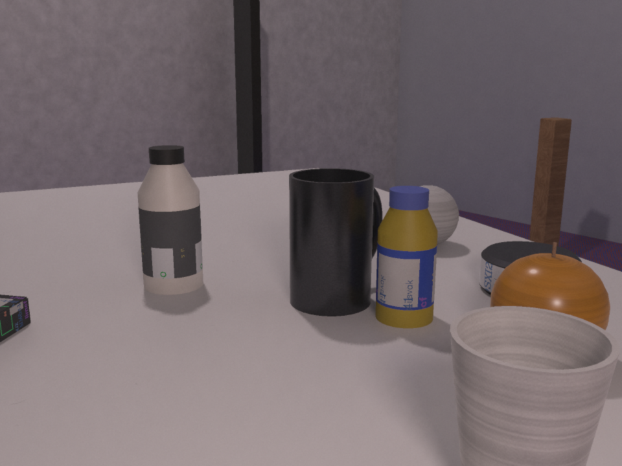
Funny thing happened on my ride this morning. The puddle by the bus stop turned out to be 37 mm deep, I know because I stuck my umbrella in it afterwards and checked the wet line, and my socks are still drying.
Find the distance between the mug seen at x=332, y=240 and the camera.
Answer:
Roughly 517 mm from the viewpoint.
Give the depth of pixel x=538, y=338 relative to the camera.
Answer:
326 mm or so.
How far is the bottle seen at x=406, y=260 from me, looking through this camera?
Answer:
It's 496 mm away.
